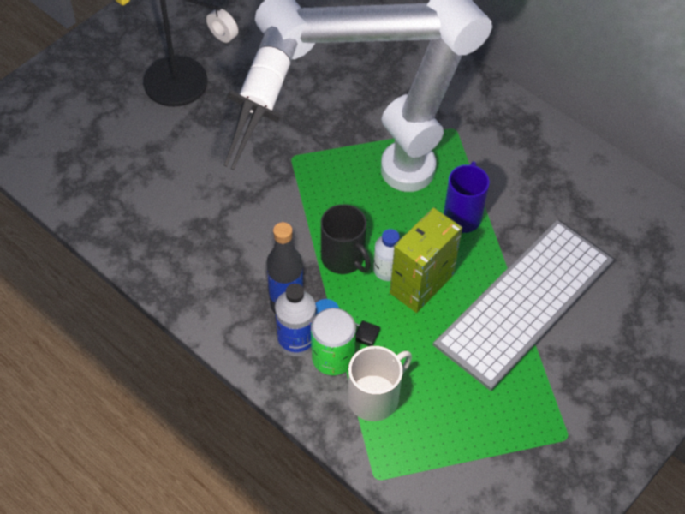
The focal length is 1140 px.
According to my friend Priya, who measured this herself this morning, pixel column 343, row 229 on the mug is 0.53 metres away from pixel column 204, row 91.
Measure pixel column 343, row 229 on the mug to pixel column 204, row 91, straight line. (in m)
0.53
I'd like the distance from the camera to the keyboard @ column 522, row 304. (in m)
2.37
